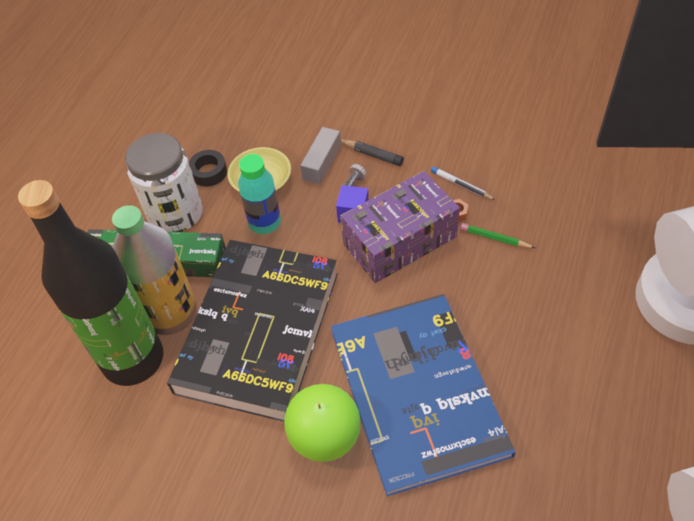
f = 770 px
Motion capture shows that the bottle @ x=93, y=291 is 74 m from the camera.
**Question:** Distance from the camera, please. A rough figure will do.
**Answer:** That 74 m doesn't fit this picture. I'd estimate 74 cm.

